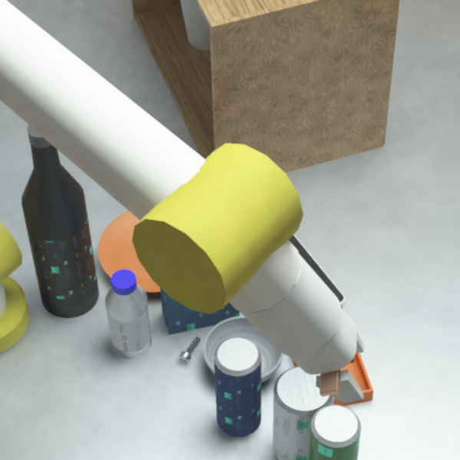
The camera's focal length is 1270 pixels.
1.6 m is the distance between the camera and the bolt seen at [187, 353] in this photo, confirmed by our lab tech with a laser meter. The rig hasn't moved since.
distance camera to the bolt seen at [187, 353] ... 1.6 m
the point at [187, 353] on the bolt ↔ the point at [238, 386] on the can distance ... 0.16 m
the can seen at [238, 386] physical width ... 0.05 m
